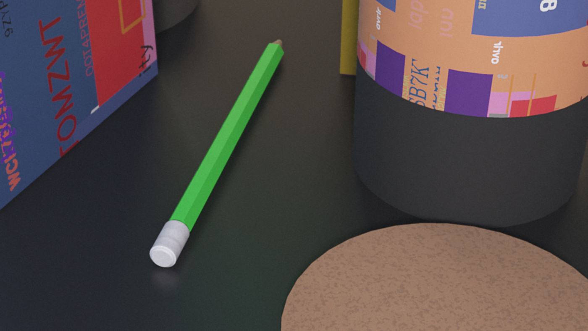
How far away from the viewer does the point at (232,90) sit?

35.6 cm

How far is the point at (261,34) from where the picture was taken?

39.5 cm

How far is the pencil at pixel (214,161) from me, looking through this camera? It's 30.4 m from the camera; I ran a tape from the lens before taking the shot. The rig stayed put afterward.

I think there's been a mix-up: it looks like 30.4 cm, not 30.4 m.

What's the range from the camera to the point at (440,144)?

27.5 cm

